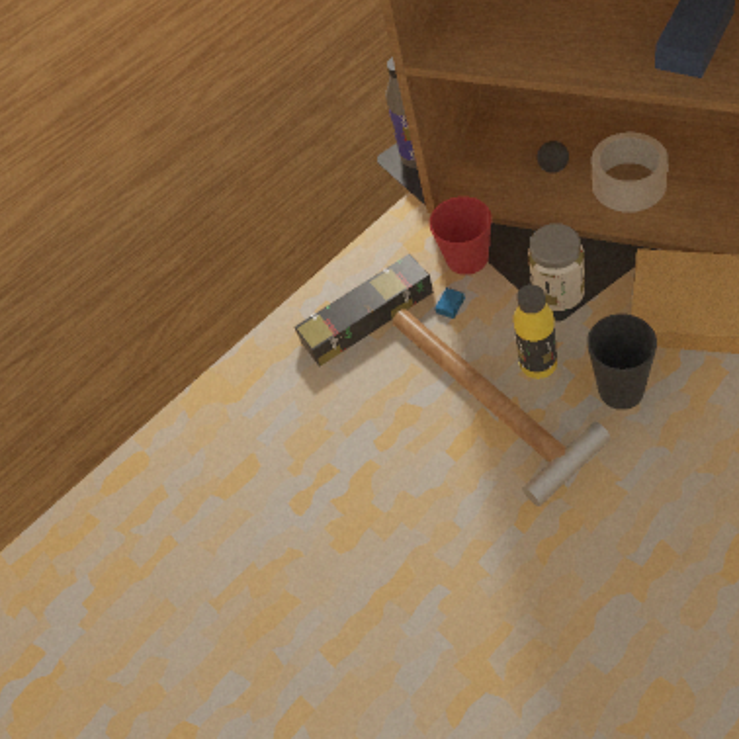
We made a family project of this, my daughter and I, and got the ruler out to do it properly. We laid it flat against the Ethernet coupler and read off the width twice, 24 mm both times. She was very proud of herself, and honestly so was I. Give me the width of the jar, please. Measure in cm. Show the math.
Distance ≈ 115.8 cm
Edge pixels: (530, 266), (583, 266)
Span in the image = 583 - 530 = 53 px
Focal length ≈ 1000 px
Actual span = distance × span in the image / focal length = 115.8 × 53 / 1000 = 6.1 cm
